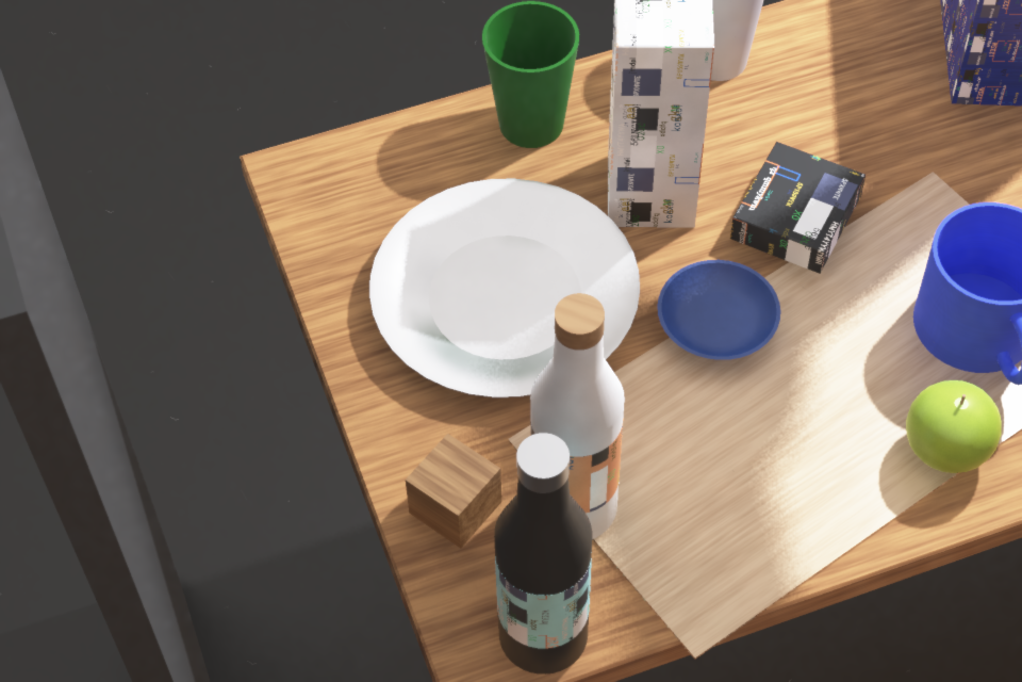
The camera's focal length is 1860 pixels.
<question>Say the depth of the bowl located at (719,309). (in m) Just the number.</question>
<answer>1.389</answer>
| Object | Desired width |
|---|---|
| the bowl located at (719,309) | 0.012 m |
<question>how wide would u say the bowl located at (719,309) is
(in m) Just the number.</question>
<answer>0.09</answer>
